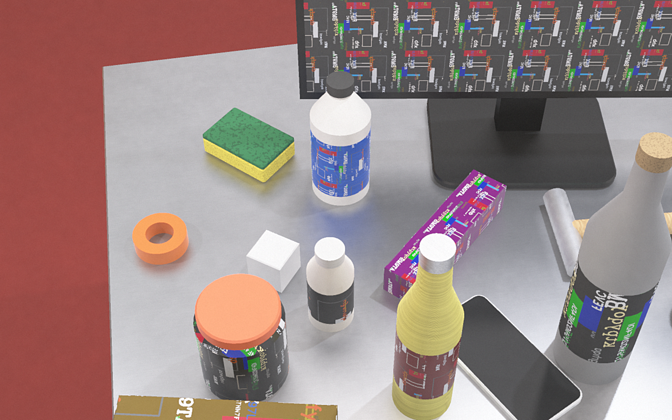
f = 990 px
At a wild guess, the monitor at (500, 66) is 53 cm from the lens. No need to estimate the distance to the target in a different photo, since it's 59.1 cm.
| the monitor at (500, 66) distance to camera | 113.6 cm |
